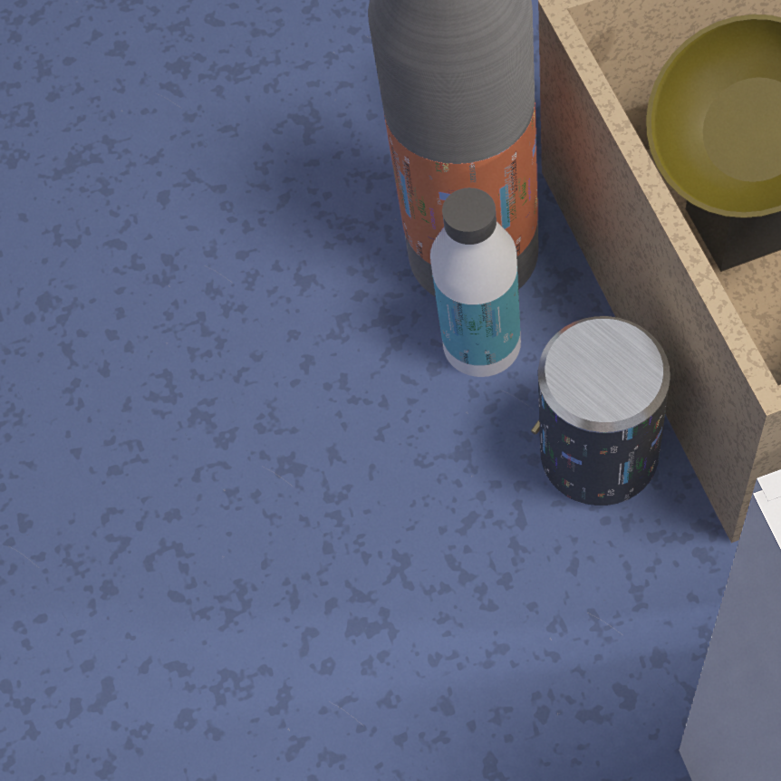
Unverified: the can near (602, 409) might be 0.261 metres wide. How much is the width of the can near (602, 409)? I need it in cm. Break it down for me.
Distance ≈ 80.1 cm
Edge pixels: (539, 411), (664, 411)
Size in pixels = 664 - 539 = 125 px
Focal length ≈ 1430 px
Real size = distance · size in pixels / focal length = 80.1 · 125 / 1430 = 7.0 cm
